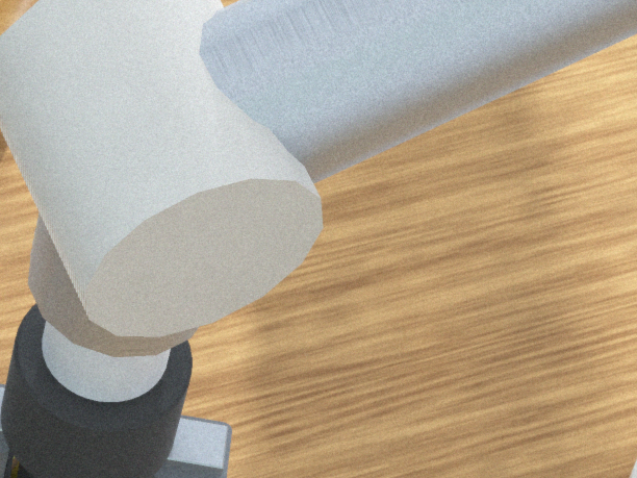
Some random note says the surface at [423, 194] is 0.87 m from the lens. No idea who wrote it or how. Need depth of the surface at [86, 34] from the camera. 1.36 m
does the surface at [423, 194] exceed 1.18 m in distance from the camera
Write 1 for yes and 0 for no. 1
